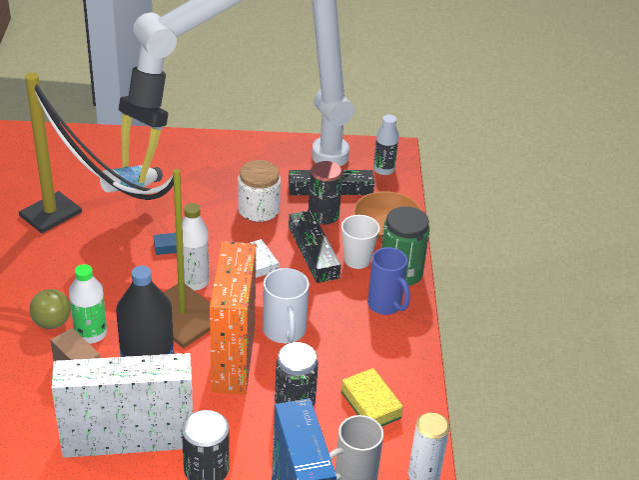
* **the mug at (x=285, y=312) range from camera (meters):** 2
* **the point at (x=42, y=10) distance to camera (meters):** 4.18
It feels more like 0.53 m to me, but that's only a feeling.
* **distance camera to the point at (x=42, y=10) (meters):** 4.18
